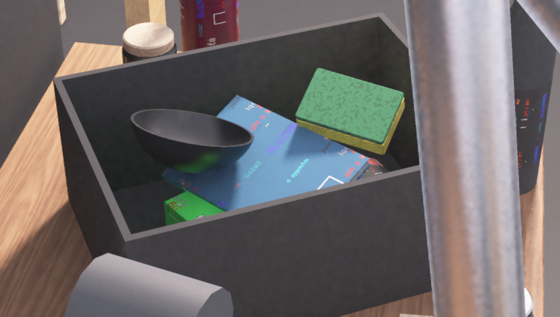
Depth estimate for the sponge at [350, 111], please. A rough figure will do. The camera is 135 cm from the sponge at [350, 111].
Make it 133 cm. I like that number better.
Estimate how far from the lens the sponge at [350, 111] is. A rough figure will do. Somewhere near 135 cm.
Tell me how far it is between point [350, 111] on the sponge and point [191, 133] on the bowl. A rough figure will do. My estimate is 18 cm.
